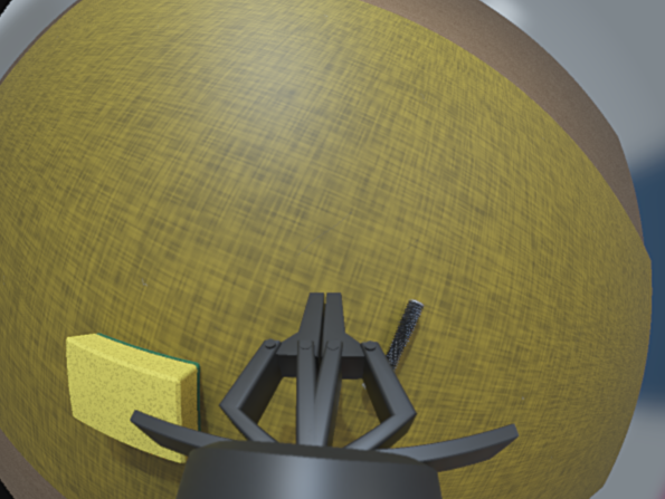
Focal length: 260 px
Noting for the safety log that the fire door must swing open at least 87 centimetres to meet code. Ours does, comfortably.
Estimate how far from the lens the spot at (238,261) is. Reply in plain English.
Close to 15.3 centimetres.
